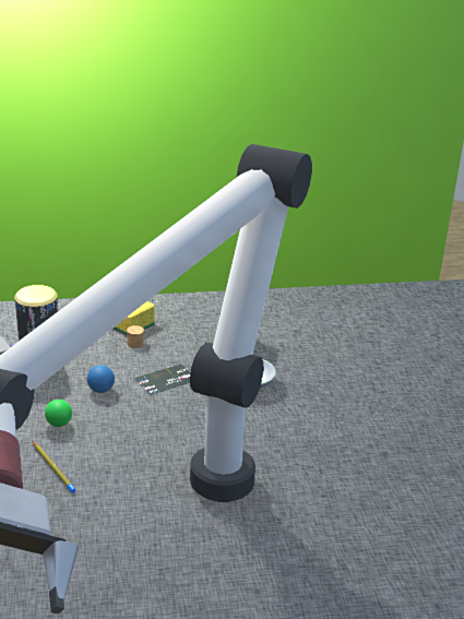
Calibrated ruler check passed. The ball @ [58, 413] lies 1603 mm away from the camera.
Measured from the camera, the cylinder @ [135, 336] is 1875 mm away.
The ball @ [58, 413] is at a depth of 1603 mm.
